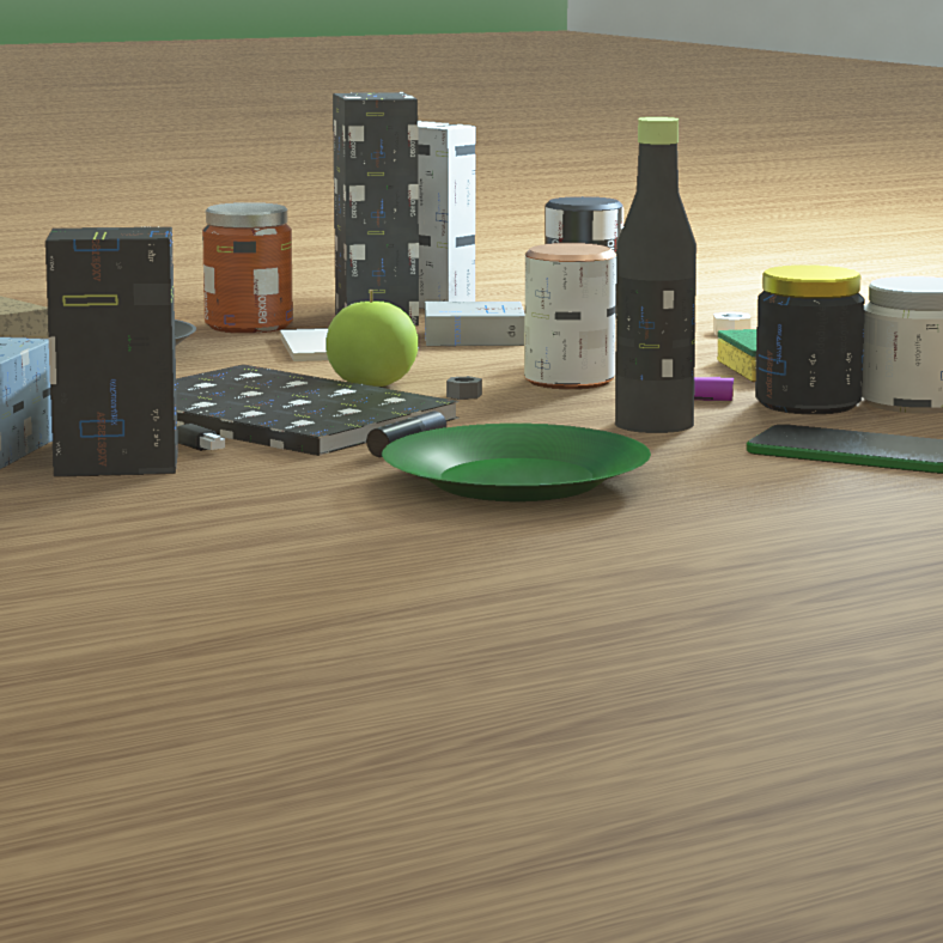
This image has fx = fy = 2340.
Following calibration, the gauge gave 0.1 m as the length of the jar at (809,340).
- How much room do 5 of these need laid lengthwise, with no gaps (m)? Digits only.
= 0.5
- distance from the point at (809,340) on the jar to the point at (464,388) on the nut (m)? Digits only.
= 0.24
